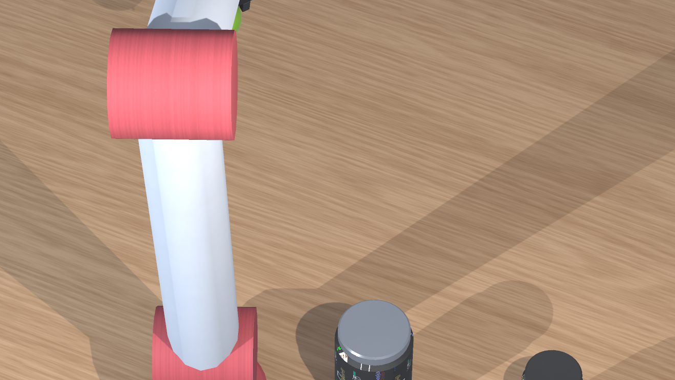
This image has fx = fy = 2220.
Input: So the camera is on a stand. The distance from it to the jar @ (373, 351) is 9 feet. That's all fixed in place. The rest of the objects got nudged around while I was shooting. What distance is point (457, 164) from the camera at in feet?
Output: Depth: 10 feet.
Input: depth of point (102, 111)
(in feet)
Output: It's 11 feet away.
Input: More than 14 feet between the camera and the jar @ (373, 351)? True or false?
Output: False.
